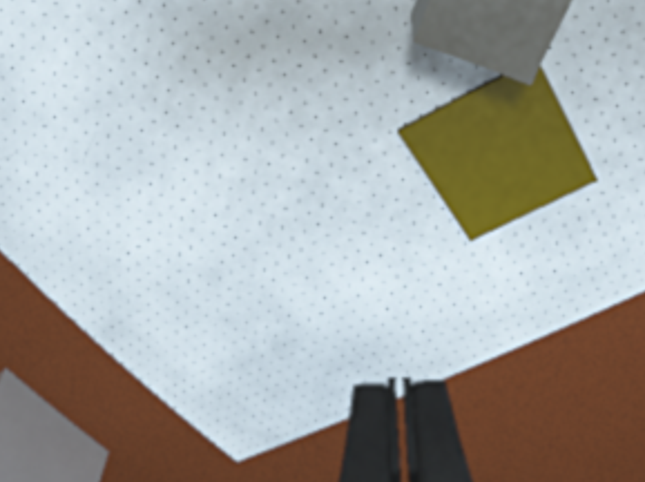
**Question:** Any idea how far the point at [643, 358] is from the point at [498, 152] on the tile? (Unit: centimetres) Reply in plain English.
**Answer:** Estimated: 117.2 cm.

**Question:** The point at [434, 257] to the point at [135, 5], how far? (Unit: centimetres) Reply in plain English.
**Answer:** I'd say 19.2 cm.

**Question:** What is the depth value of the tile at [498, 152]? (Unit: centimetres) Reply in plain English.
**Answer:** The camera is 30.7 cm from the tile at [498, 152].

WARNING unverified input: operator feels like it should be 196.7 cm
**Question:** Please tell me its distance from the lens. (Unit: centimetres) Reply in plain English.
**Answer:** Looks like 30.7 cm.

